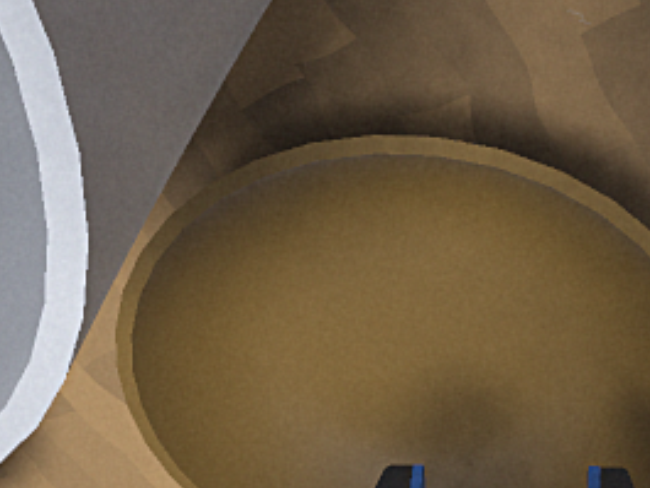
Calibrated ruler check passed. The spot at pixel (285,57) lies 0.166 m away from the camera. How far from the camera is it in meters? 0.166 m
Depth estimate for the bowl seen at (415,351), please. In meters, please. About 0.192 m
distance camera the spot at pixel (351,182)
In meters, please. About 0.168 m
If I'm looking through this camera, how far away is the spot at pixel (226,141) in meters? About 0.177 m
